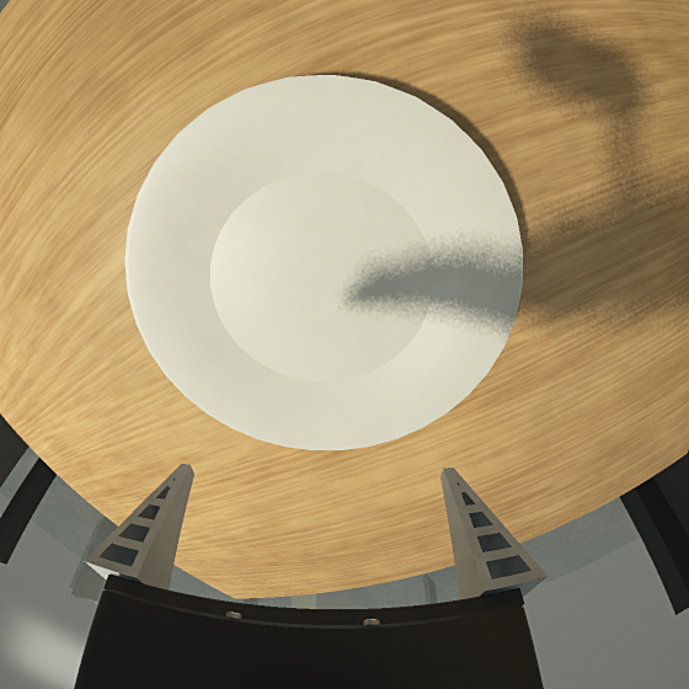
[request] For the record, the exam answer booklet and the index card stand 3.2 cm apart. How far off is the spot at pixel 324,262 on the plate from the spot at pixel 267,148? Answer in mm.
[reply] 71
